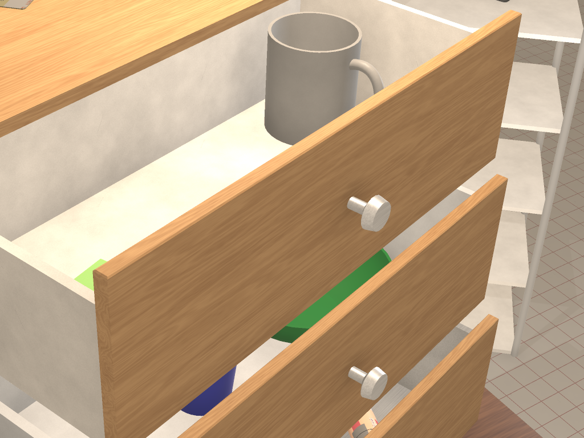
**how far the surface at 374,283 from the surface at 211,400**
183 millimeters.

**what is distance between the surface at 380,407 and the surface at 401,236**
204 millimeters.

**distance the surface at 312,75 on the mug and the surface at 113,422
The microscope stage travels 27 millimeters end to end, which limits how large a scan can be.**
412 millimeters.

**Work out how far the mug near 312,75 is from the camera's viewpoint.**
961 millimeters.

